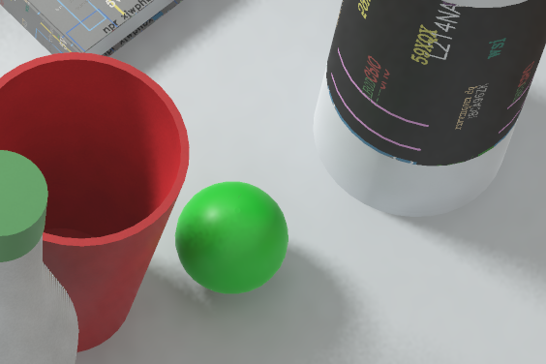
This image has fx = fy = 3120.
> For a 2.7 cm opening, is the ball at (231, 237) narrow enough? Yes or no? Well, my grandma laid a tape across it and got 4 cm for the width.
no
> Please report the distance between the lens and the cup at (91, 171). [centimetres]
111.2 cm
